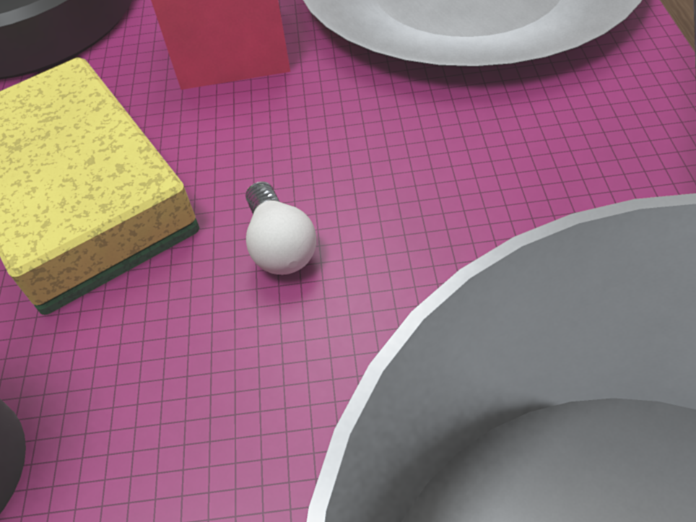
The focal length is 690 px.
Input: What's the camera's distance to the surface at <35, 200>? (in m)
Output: 0.265m
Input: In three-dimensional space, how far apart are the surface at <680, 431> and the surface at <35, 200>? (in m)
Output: 0.241m
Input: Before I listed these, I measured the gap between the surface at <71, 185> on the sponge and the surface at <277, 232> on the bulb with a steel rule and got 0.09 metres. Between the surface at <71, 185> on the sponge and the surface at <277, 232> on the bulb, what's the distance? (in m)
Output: 0.09m
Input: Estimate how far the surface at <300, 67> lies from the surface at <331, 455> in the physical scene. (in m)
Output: 0.272m
